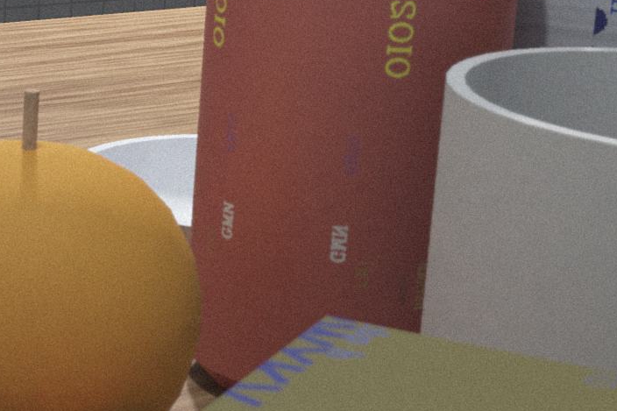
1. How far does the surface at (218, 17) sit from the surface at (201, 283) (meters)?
0.053
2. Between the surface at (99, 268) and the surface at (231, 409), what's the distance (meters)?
0.108
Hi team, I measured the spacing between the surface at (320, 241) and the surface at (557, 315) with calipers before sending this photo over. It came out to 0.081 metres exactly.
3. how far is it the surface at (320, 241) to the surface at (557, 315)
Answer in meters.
0.081
